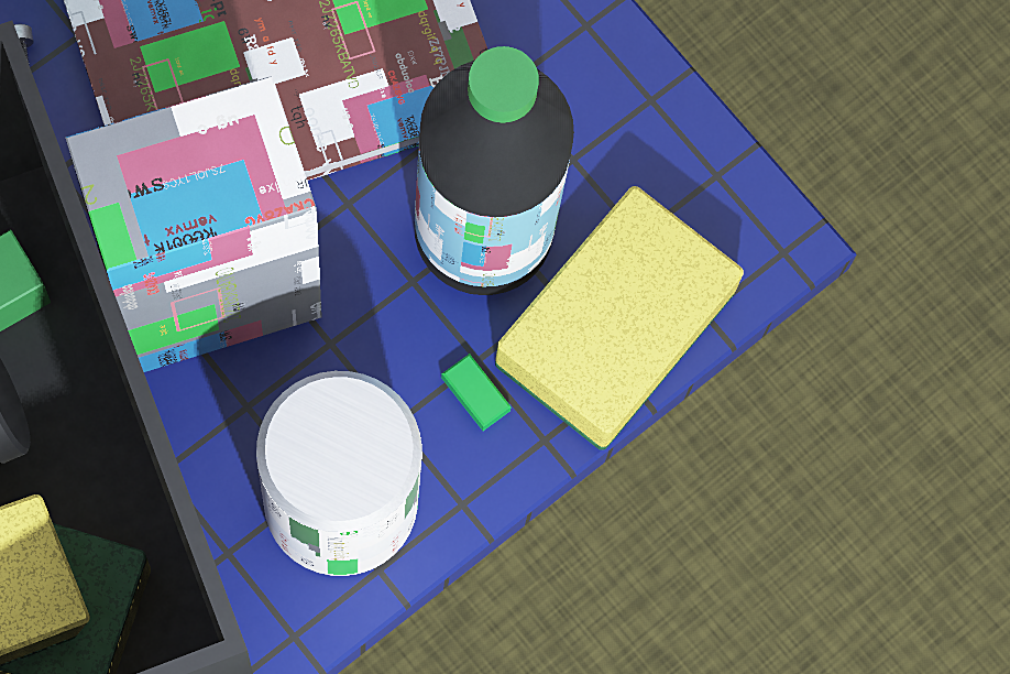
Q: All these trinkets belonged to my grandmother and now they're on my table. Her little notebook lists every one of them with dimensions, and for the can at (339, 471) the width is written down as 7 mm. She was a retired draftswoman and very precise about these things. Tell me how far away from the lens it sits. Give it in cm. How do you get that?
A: 7 mm can't be right, so I'll go by the picture.
Physical size ~ 7.1 cm
Edge pixels: (259, 473), (419, 473)
Size in pixels = 419 - 259 = 160 px
Focal length ~ 2800 px
Depth = focal length * physical size / size in pixels = 2800 * 7.1 / 160 = 124.2 cm
